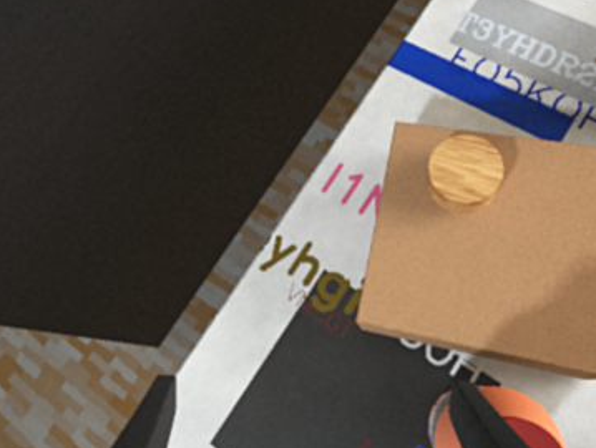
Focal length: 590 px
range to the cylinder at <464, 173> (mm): 305
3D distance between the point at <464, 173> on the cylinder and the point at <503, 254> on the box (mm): 48
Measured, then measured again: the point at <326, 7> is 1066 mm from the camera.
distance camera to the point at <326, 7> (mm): 1066
